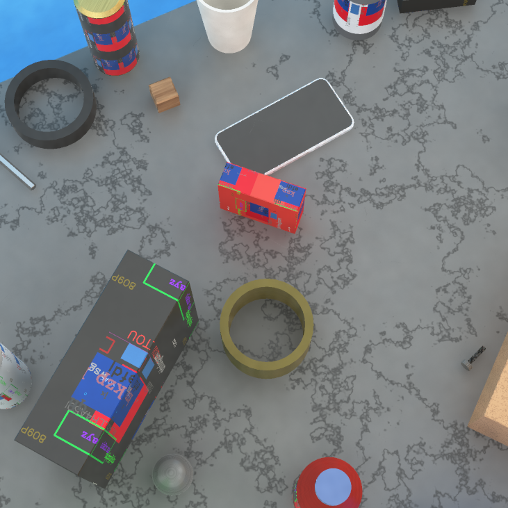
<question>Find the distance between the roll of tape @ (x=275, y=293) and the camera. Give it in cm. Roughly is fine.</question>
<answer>approximately 104 cm</answer>
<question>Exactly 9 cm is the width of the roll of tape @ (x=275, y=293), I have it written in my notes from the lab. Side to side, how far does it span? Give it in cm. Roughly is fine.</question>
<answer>9 cm</answer>
